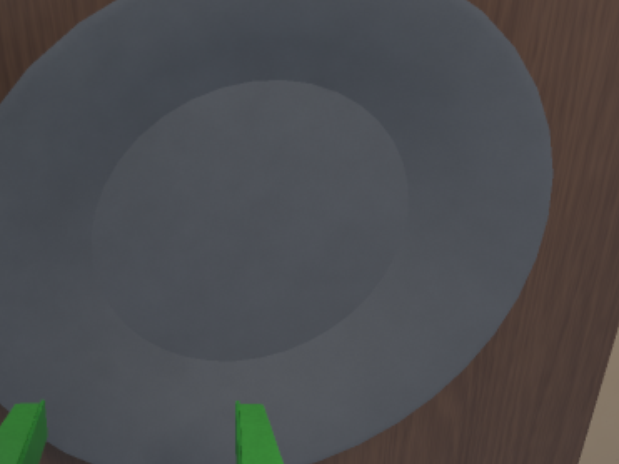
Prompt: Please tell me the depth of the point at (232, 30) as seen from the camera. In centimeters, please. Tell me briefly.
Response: 18.7 cm from the camera.

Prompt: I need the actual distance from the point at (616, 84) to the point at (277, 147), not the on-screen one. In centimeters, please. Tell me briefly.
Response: The distance is about 11.3 cm.

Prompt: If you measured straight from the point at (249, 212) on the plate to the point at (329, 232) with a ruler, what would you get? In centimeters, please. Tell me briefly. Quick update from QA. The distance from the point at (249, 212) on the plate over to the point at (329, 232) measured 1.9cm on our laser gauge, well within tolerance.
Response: No need to estimate: it's 1.9 cm.

